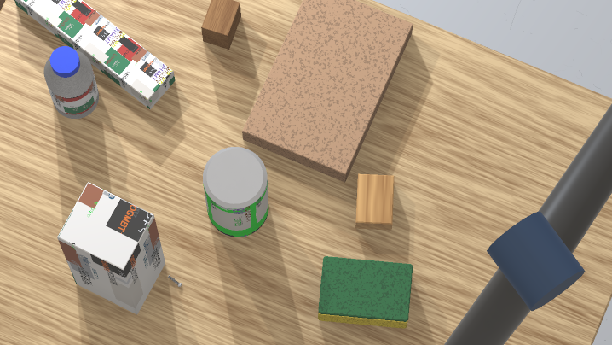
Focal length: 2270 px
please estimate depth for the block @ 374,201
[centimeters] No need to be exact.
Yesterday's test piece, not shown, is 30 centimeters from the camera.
242
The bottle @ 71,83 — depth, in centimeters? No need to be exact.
238
